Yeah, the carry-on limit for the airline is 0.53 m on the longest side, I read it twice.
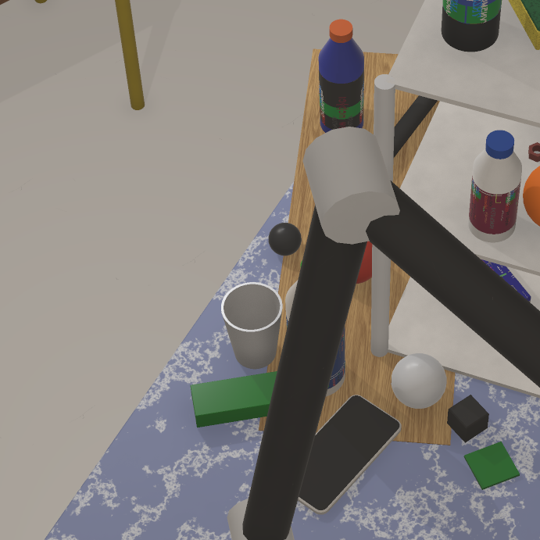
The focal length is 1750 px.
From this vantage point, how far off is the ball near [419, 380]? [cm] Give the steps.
Real size ≈ 6.4 cm
Edges: (391, 380), (445, 380)
Apparent size = 445 - 391 = 54 px
Distance from the camera = focal length · real size / apparent size = 1750 · 6.4 / 54 = 207.4 cm
